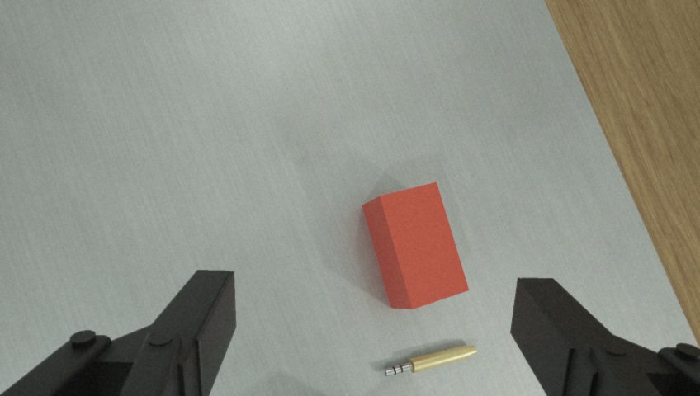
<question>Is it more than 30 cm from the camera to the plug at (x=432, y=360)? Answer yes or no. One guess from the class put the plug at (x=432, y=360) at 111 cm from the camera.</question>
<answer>no</answer>
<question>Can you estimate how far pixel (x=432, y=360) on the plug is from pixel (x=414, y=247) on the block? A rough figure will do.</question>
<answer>6 cm</answer>
